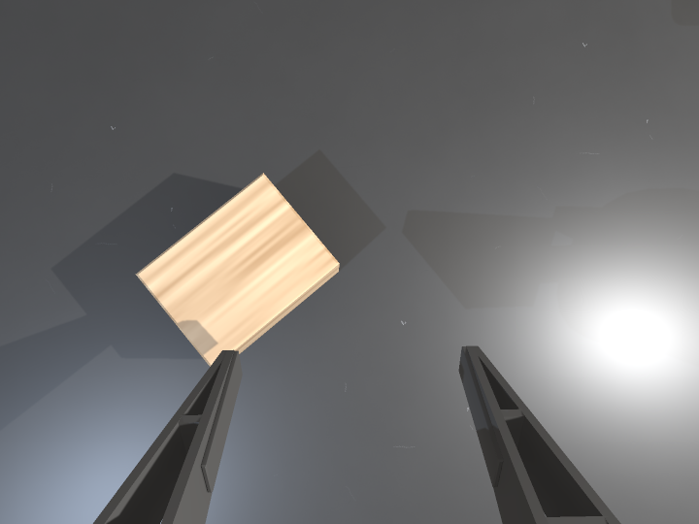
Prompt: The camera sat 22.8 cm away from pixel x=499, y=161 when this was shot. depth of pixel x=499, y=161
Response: 22.8 cm

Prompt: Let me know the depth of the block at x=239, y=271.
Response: 18.1 cm

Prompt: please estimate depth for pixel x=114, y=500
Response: 7.9 cm

